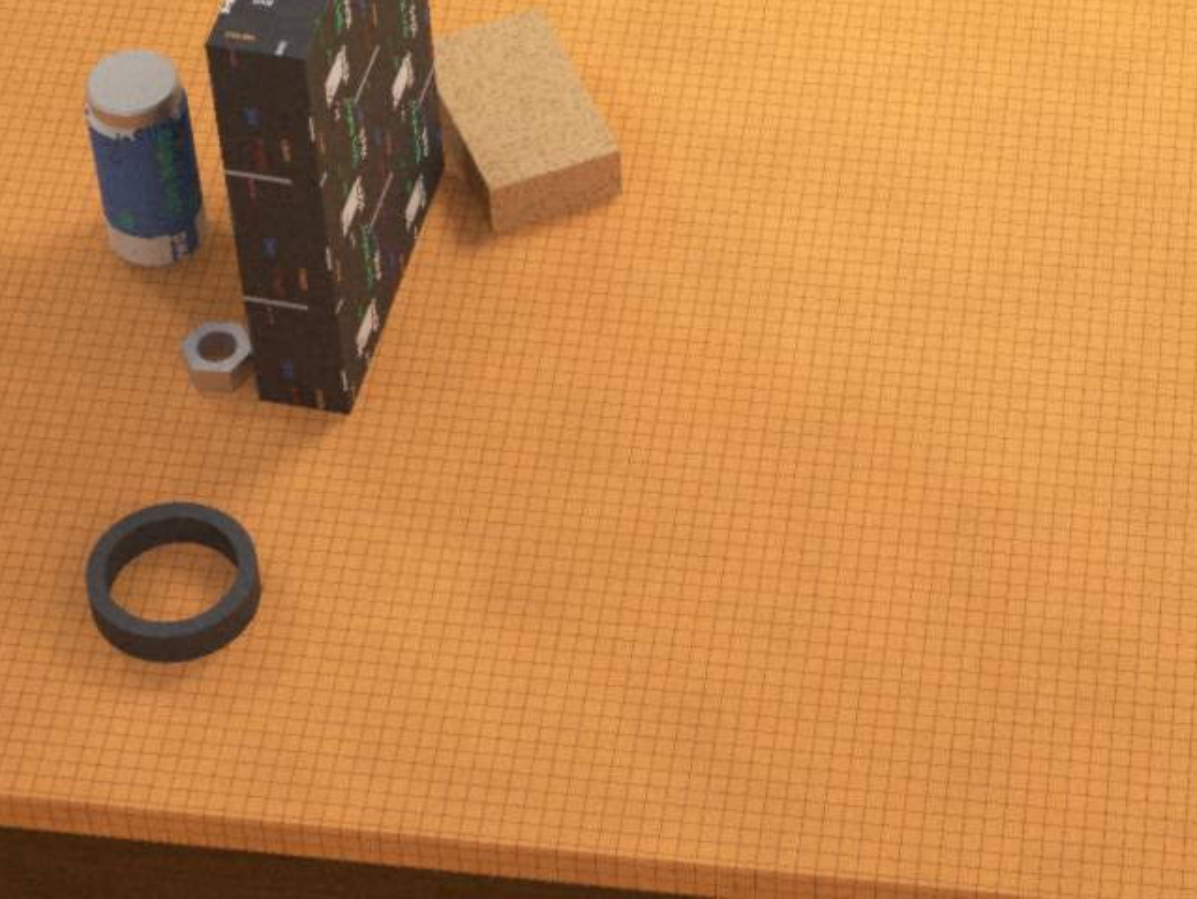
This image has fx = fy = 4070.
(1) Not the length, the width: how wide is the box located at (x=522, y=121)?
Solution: Probably around 10 cm.
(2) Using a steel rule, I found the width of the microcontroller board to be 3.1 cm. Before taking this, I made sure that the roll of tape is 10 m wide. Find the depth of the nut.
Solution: That's 245 cm.
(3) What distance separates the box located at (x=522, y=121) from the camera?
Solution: 253 cm.
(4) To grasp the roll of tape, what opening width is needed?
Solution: About 10 cm, going by the photo. Is 10 m a typo?
